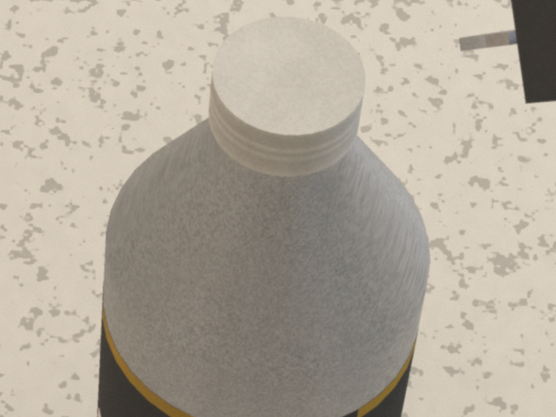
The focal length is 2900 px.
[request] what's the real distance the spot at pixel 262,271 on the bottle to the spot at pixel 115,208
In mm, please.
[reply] 46mm
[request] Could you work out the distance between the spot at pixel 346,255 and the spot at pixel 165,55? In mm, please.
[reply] 236mm
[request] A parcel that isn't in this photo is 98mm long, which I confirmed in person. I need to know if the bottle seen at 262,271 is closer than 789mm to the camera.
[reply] yes
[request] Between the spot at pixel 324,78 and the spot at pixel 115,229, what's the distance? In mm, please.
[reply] 66mm
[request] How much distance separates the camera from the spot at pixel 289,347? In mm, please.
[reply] 586mm
